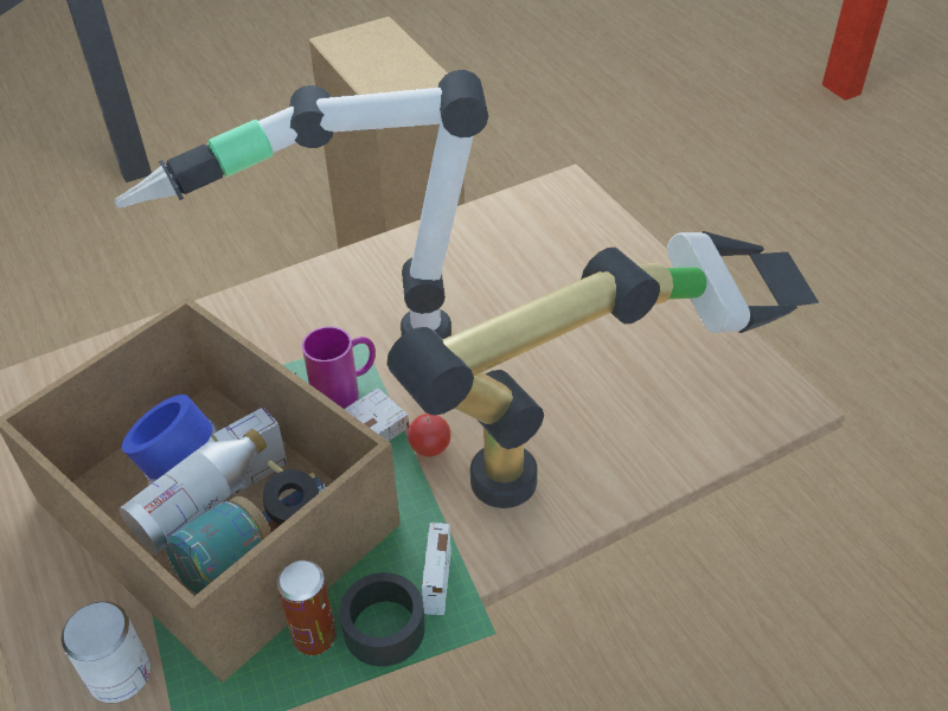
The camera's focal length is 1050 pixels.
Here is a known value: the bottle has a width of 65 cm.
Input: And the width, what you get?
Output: It looks closer to 65 mm, so I'd double-check that 65 cm.
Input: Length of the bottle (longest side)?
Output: 187 mm.
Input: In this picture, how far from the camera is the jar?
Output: 1190 mm.
